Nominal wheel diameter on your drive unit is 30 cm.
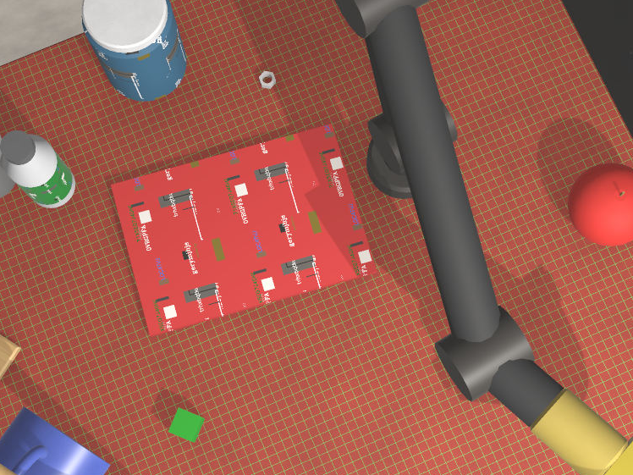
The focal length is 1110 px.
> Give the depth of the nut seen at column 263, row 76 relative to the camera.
119 cm
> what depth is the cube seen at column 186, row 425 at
109 cm
